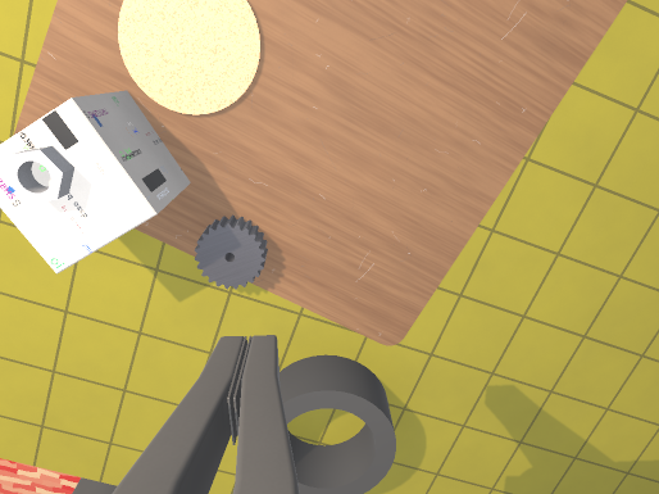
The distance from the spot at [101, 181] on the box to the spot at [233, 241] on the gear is 101 mm.
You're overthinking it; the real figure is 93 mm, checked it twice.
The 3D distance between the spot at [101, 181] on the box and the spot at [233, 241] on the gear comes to 93 mm.
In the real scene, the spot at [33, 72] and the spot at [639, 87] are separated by 373 mm, point to point.
